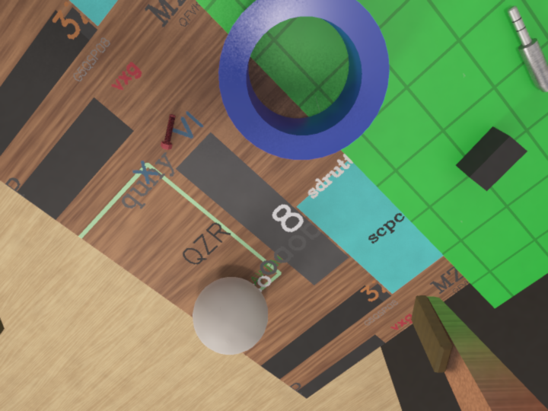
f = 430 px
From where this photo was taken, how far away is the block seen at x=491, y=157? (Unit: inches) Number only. 13.1
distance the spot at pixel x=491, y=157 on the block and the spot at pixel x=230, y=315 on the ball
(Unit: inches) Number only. 9.4
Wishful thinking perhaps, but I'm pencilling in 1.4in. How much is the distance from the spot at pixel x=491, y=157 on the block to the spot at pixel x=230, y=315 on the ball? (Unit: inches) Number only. 9.4
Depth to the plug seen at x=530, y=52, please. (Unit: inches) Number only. 12.4
